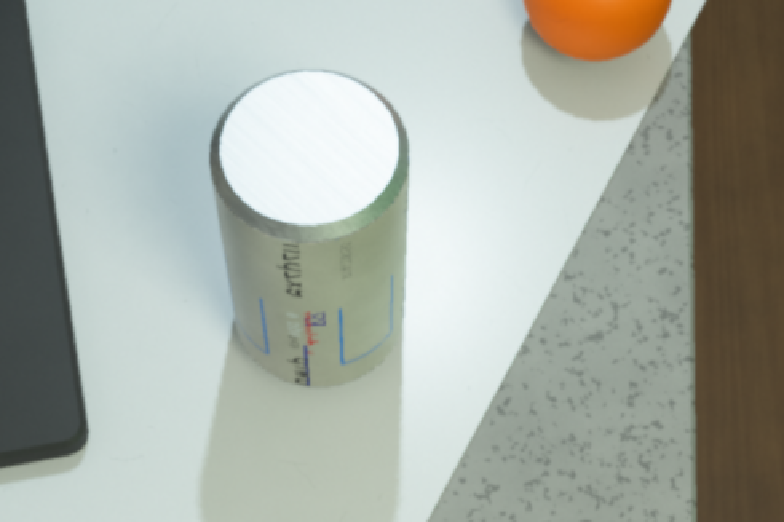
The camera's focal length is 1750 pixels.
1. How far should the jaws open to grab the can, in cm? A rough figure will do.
6
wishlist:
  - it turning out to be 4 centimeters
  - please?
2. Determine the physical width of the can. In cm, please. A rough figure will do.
6
